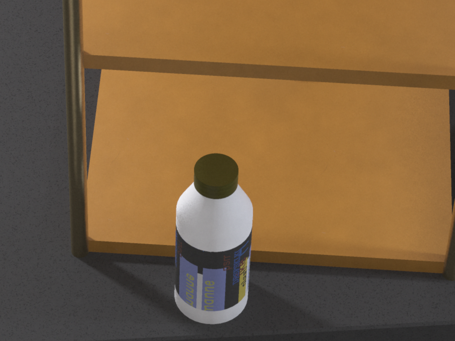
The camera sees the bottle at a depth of 1.4 meters.
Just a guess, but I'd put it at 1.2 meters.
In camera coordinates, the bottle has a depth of 1.4 meters.
